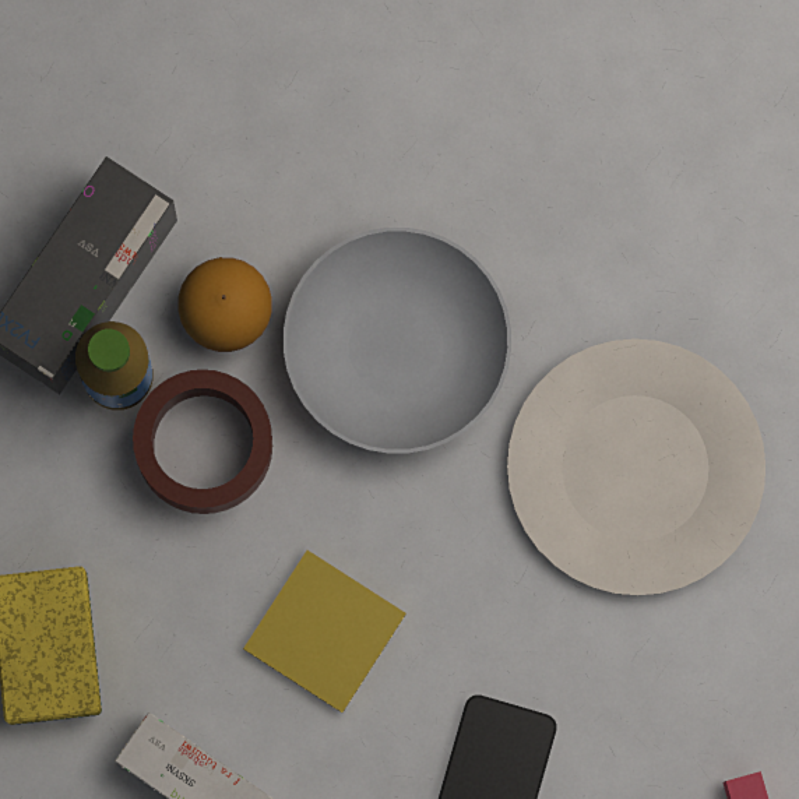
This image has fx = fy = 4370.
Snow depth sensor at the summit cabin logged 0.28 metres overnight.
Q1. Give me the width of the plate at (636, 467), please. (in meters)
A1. 0.19 metres

